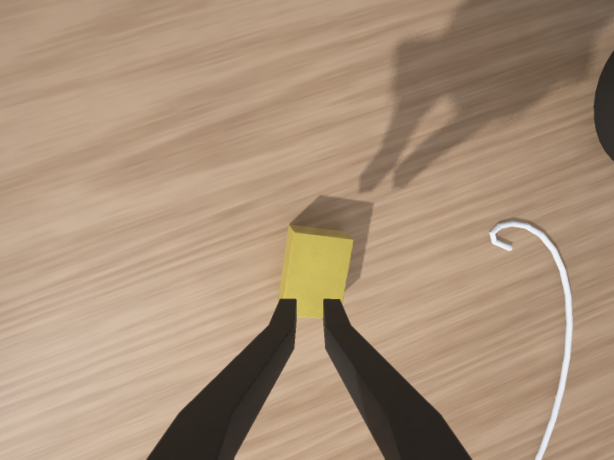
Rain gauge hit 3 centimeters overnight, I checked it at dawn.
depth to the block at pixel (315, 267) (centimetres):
17
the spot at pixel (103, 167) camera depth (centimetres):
16
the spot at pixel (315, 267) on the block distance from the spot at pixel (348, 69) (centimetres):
10
